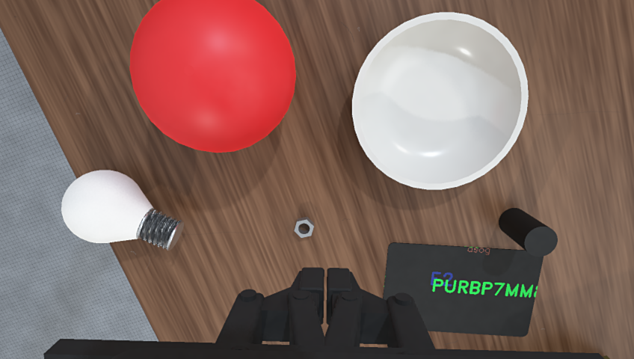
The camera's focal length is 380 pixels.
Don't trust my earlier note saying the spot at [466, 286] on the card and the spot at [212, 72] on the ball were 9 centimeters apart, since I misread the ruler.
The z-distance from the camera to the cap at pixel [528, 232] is 18 centimeters.
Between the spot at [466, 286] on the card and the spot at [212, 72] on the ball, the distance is 18 centimeters.
